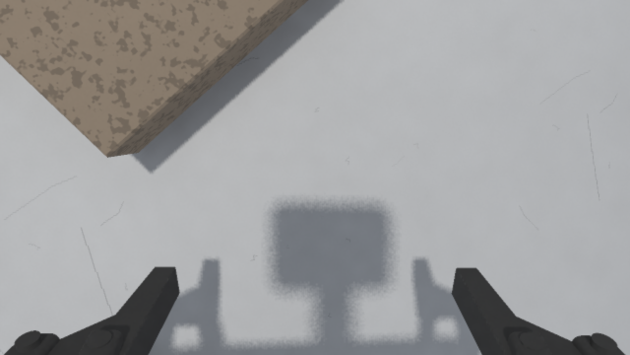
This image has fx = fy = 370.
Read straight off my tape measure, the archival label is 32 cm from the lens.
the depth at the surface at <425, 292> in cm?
18

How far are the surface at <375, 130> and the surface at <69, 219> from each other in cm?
13.1

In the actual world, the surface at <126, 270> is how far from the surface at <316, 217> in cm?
8.2

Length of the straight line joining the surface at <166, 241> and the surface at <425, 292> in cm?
12.1

